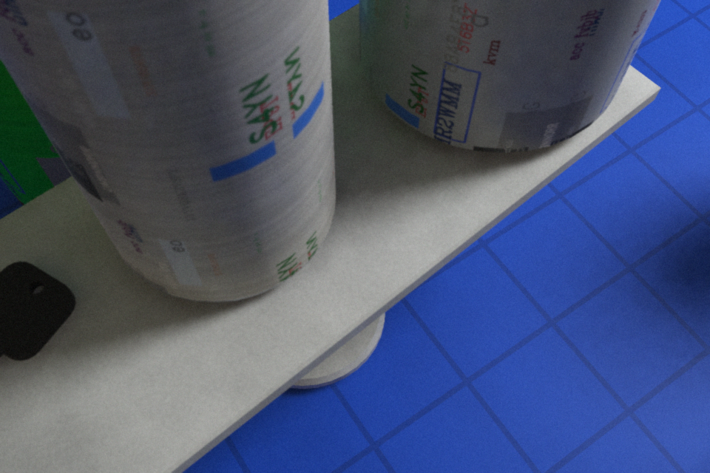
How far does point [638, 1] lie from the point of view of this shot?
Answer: approximately 17.7cm
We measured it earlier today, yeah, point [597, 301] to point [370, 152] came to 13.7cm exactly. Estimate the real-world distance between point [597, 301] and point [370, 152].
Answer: 13.7cm
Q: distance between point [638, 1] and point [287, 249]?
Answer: approximately 10.7cm
